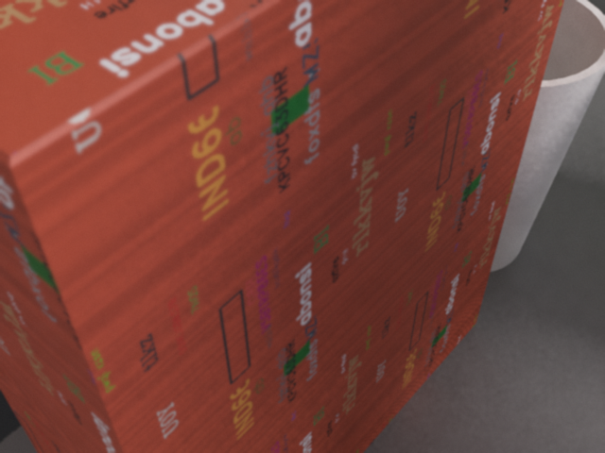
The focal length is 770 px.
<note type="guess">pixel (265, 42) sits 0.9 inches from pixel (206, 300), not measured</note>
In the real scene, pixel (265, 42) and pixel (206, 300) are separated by 1.9 inches, point to point.
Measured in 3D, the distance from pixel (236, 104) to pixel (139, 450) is 2.9 inches.
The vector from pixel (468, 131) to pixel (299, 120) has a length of 3.2 inches.
